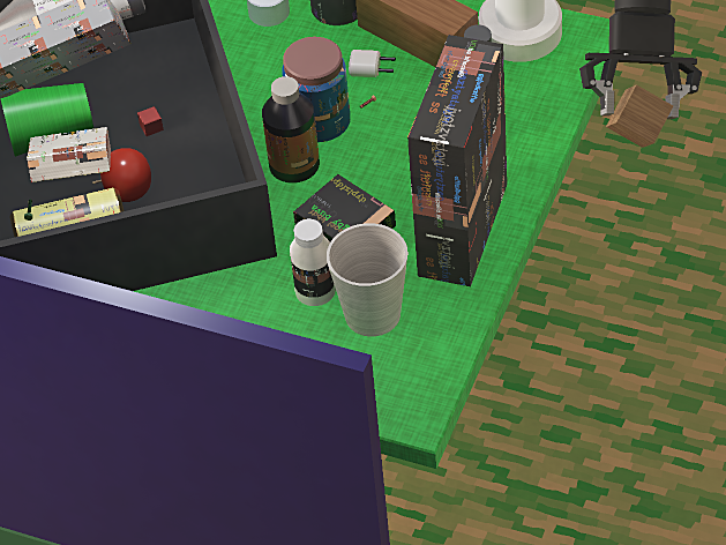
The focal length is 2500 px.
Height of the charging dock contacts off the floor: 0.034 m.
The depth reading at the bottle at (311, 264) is 2.6 m.
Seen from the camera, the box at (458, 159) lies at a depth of 2.6 m.
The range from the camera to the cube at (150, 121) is 2.9 m.
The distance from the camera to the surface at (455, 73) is 2.6 m.
